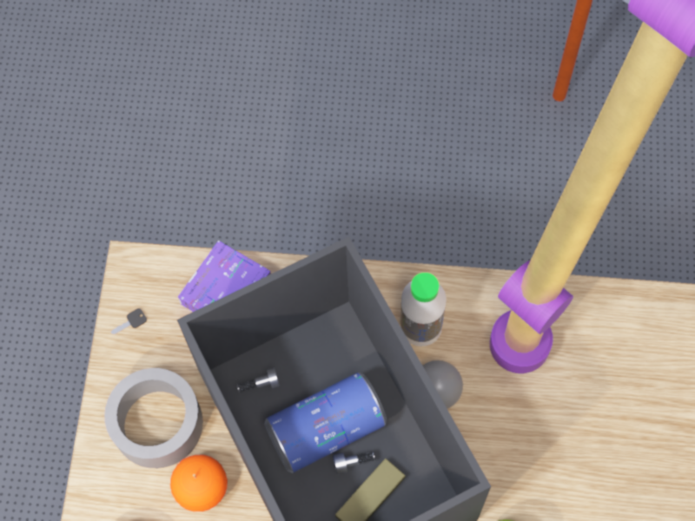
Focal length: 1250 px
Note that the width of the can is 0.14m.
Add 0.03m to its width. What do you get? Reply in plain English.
It works out to 0.17m.
